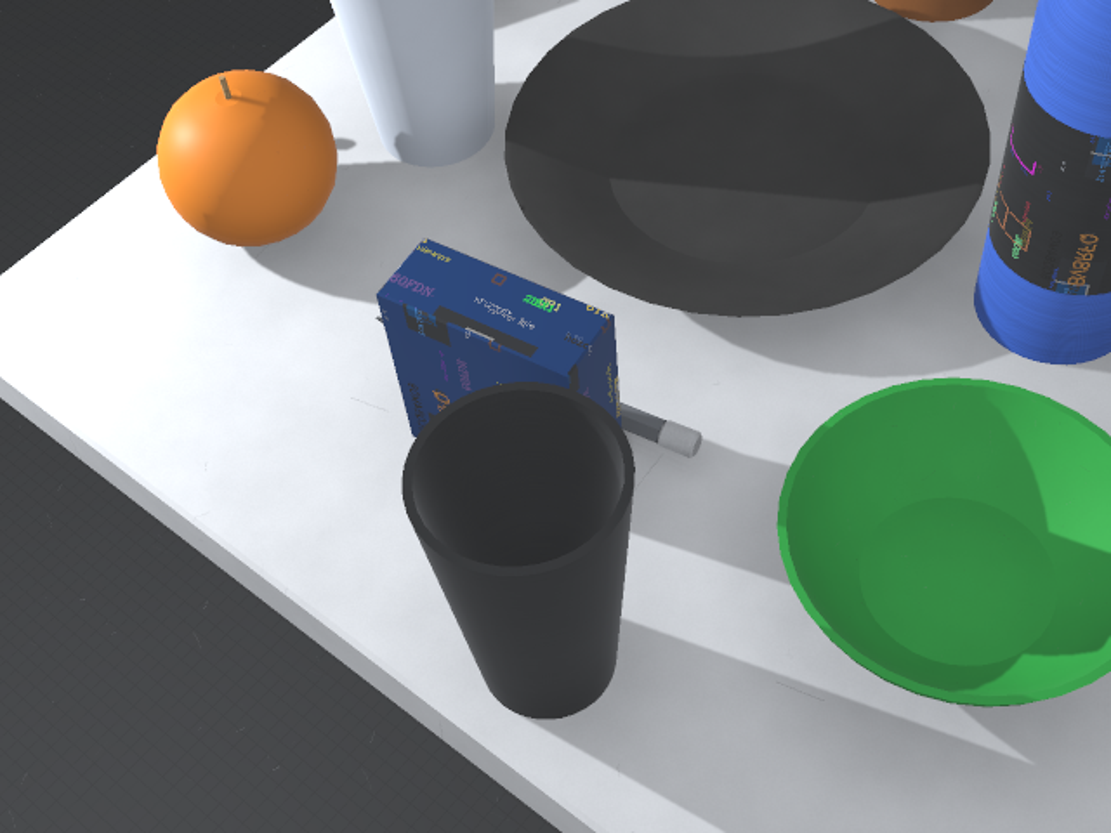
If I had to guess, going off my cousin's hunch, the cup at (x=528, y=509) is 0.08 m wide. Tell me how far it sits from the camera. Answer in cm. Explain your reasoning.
Real span ≈ 6.0 cm
Opposite edges: (444, 590), (631, 502)
Span in the image = √((631 − 444)² + (590 − 502)²) = 207 px
Focal length ≈ 1540 px
Depth = focal length × real span ÷ span in the image = 1540 × 6.0 ÷ 207 = 44.6 cm
